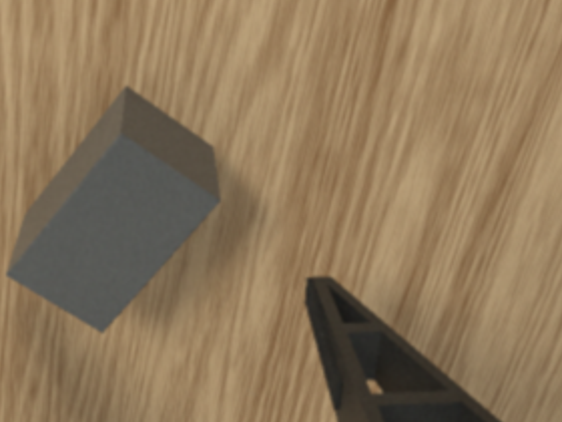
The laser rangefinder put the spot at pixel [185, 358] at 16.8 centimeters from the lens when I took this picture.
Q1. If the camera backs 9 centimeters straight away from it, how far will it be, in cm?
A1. 25.8 centimeters

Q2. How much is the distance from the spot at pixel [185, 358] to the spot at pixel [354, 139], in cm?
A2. 5.8 centimeters

